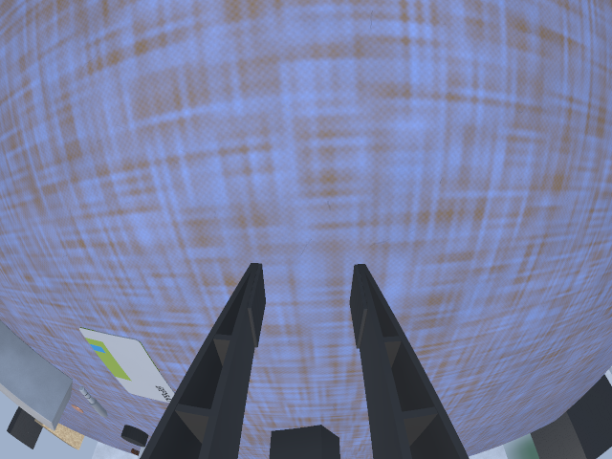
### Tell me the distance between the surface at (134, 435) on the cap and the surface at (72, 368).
13.1 centimeters.

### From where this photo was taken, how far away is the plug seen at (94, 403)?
20 centimeters.

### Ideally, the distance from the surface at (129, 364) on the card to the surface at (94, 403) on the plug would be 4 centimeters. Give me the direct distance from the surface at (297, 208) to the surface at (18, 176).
14 centimeters.

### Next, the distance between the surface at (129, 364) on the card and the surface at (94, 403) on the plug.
14.7 centimeters.

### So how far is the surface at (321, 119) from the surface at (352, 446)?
29.2 centimeters.

